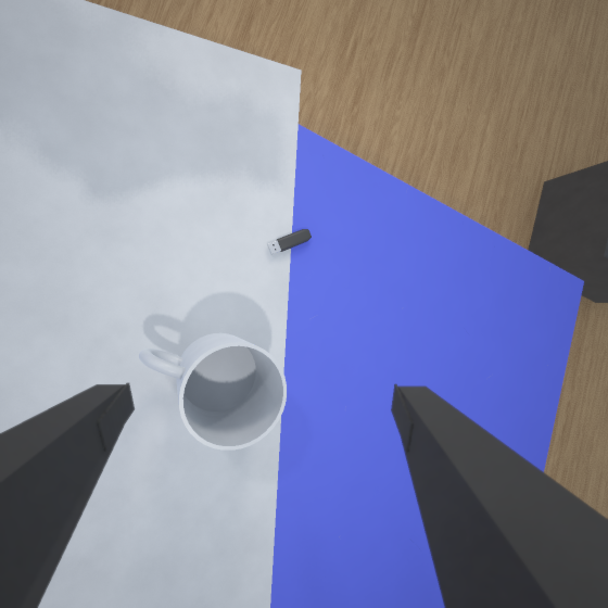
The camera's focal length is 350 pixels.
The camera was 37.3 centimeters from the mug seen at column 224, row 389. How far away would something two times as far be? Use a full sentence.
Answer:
Going by the figure you gave, it's 74.6 centimeters.
